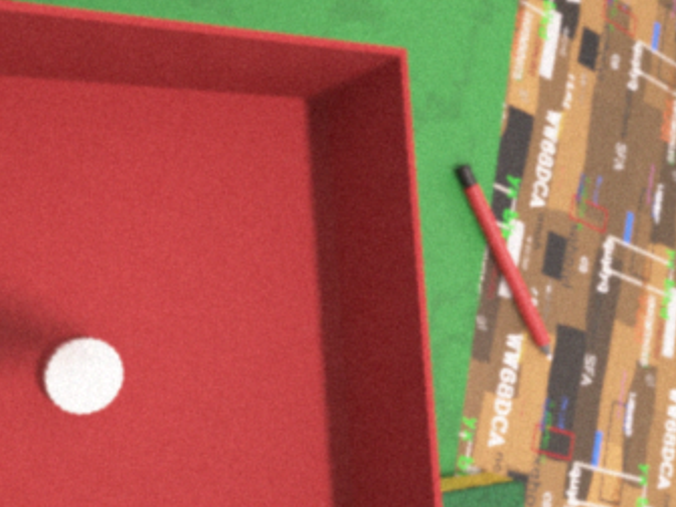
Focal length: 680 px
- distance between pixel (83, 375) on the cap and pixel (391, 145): 0.174 meters
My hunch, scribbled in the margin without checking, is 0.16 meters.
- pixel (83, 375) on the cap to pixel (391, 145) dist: 0.174 meters
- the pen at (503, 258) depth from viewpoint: 0.424 meters
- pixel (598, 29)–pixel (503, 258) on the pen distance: 0.2 meters
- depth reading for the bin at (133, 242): 0.322 meters
